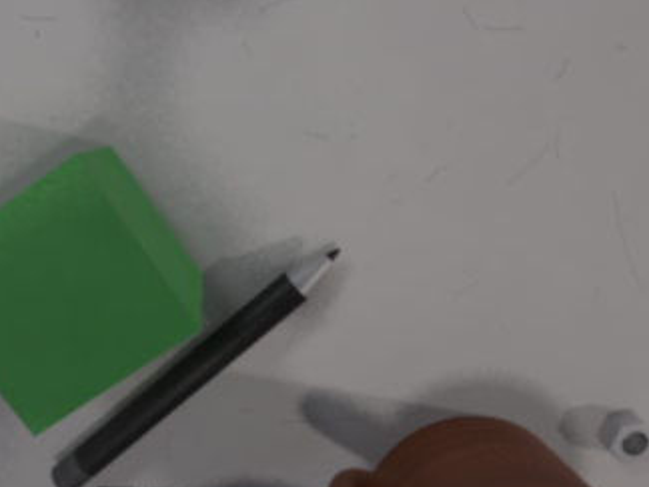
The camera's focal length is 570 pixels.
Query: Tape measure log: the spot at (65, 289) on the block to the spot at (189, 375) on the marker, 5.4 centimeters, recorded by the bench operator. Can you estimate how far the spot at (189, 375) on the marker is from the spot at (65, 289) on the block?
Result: 5.4 centimeters
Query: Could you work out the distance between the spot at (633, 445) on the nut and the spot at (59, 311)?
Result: 17 centimeters
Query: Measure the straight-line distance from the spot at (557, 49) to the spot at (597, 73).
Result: 1.3 centimeters
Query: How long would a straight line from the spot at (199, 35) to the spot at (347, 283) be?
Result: 7.9 centimeters
